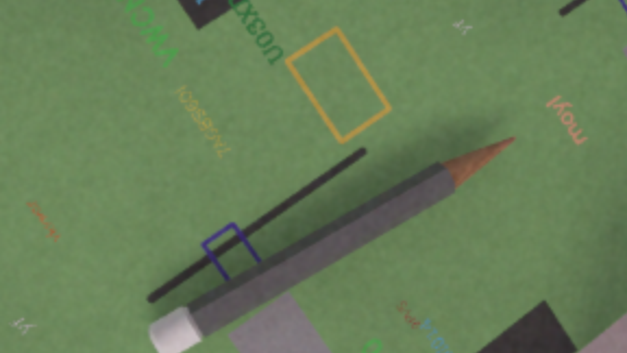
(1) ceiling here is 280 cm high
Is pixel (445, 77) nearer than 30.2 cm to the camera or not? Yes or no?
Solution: Yes
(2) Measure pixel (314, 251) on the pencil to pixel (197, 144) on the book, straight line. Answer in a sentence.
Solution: A straight line from pixel (314, 251) on the pencil to pixel (197, 144) on the book would be 3.8 cm long.
